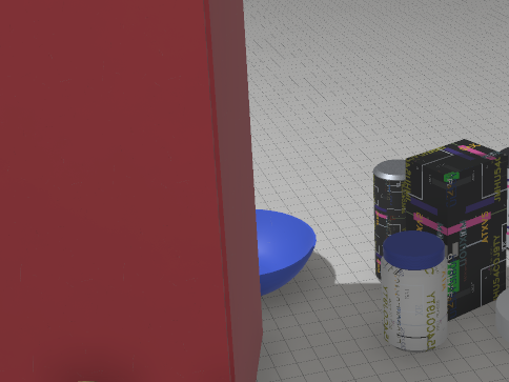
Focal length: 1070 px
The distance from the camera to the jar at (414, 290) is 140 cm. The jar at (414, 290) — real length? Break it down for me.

Distance = 140.0 cm (given)
Opposite edges: (414, 230), (414, 352)
Apparent size = 352 − 230 = 122 px
Actual size = distance × apparent size / focal length = 140.0 × 122 / 1070 = 16.0 cm
